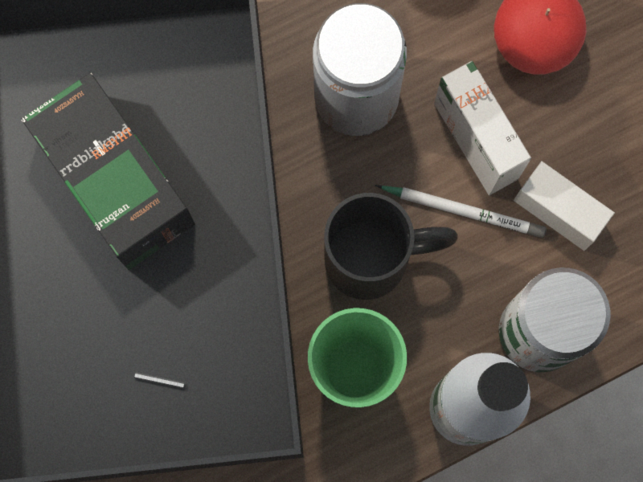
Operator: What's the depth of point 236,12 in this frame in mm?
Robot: 1141
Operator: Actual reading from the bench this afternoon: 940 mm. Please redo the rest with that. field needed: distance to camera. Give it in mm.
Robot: 940
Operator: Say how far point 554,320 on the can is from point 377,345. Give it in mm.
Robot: 129
